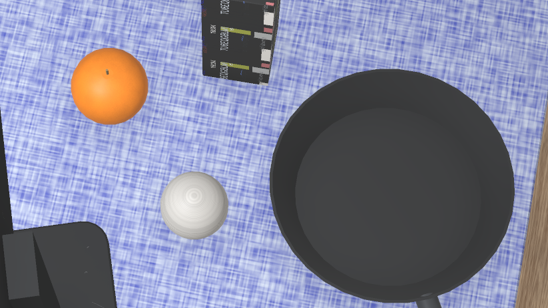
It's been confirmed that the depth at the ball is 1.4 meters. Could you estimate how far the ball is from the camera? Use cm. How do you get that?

Distance from the camera = 140.0 cm (as stated)
So the depth is 140.0 cm.
